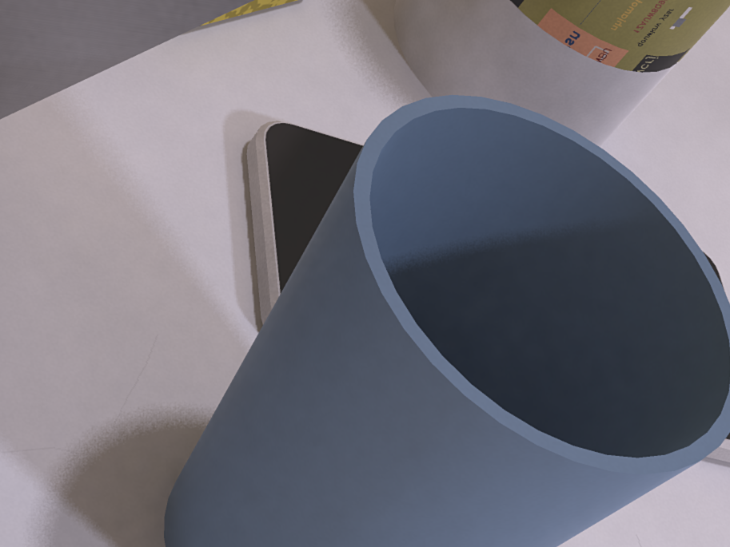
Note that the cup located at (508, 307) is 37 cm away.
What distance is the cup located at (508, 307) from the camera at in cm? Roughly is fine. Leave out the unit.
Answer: 37
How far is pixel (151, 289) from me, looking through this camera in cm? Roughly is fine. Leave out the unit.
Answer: 42
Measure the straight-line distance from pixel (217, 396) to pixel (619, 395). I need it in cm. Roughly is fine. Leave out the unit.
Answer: 11
